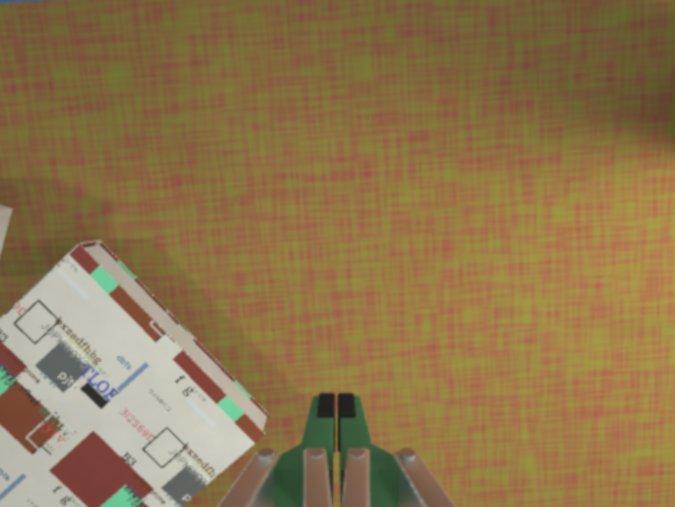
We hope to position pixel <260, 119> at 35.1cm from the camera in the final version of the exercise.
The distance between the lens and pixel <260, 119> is 27.2cm.
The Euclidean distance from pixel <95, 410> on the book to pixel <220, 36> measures 24.6cm.
